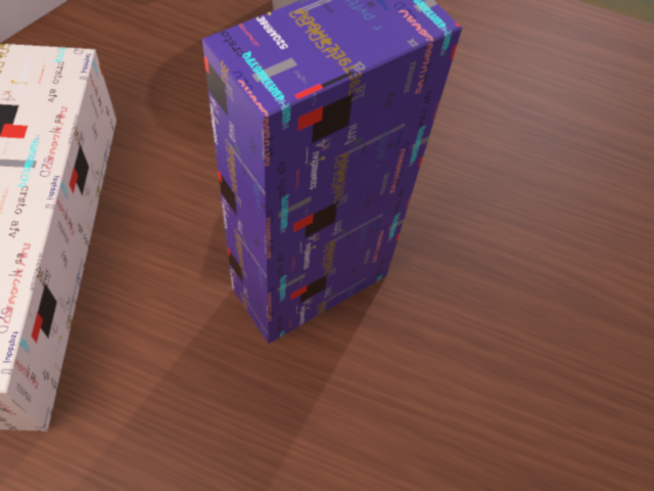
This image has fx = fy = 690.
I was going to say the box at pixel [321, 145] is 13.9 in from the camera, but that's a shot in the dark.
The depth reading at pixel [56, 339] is 14.4 in.
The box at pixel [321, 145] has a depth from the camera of 10.1 in.
